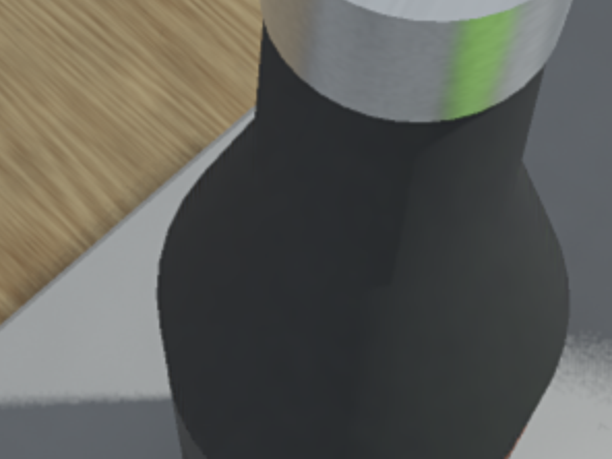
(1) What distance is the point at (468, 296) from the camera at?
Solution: around 17.6 cm
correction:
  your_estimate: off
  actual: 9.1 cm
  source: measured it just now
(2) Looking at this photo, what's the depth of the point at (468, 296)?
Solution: 9.1 cm
